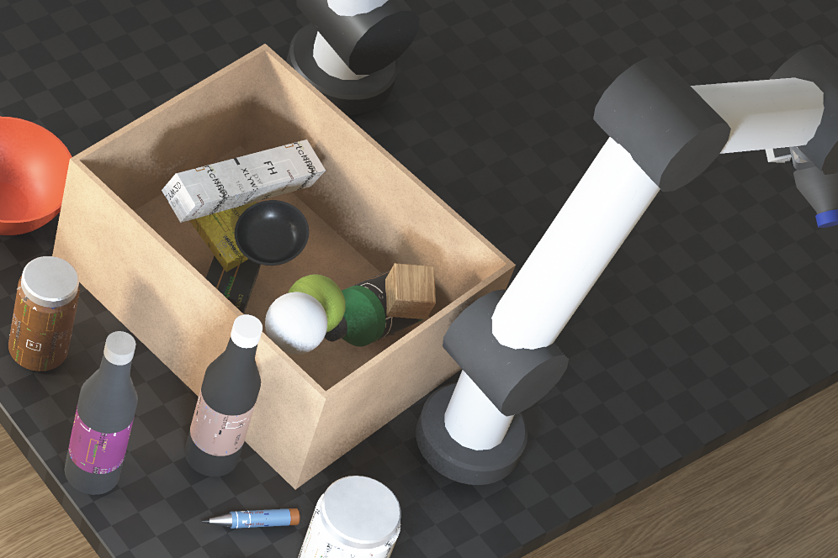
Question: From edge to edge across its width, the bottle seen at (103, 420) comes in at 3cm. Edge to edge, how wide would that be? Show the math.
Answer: Actual size ~ 3.0 cm, as given
Answer: 3.0 cm
